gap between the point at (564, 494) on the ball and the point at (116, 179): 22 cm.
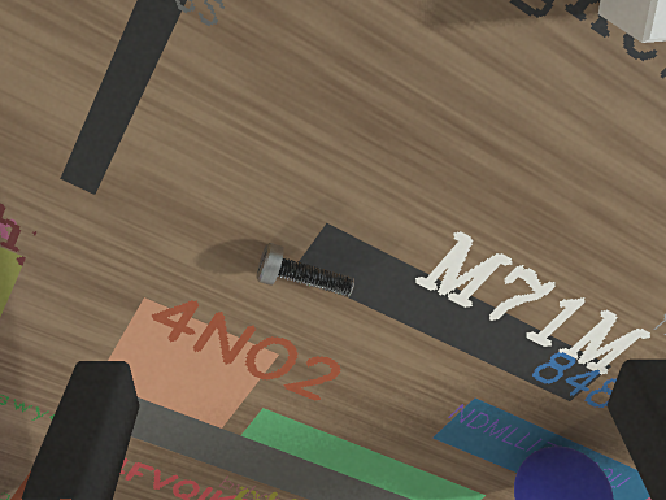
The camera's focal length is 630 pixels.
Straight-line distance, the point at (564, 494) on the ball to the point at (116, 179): 22 cm.
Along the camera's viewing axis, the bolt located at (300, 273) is 23 cm out.
